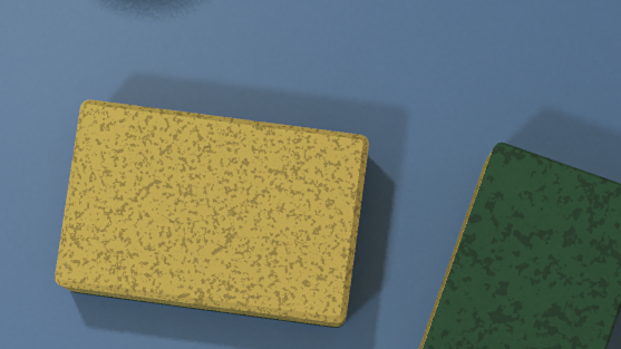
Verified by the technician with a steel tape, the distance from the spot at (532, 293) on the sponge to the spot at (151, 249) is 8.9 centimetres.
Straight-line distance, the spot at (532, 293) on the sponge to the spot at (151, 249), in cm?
8.9 centimetres
